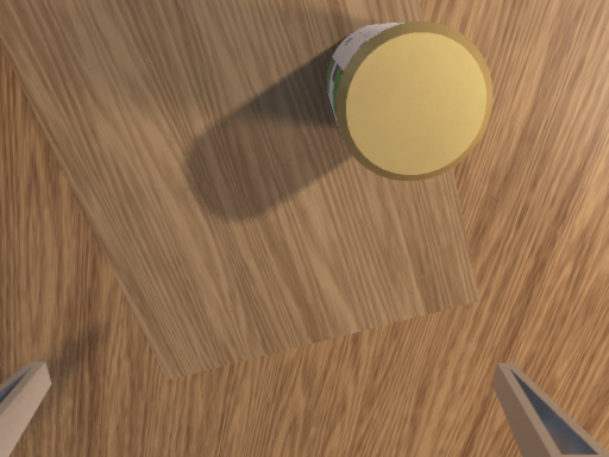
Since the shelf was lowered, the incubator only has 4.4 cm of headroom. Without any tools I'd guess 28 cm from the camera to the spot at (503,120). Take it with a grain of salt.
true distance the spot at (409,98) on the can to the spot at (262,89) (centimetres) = 14.2
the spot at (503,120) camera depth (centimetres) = 33
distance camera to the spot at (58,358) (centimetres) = 40.4
